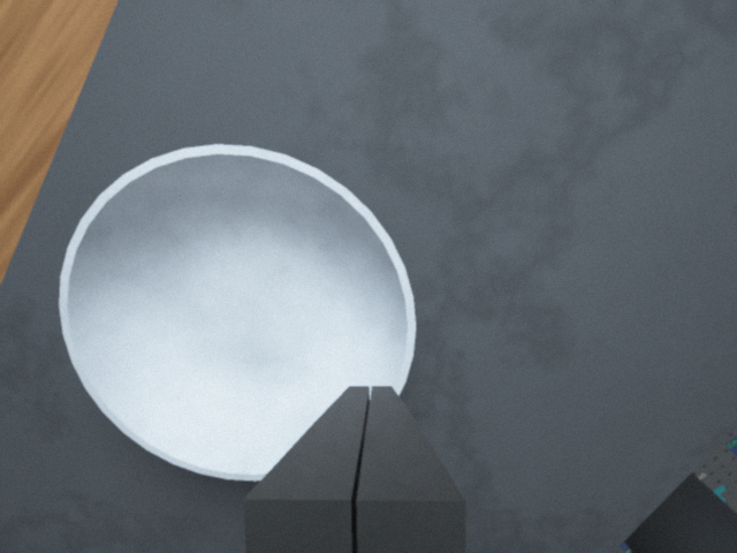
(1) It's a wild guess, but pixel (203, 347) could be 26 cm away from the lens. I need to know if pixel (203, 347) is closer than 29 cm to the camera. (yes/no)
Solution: yes
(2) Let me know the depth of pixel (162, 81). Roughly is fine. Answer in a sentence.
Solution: In camera coordinates, pixel (162, 81) has a depth of 16 cm.
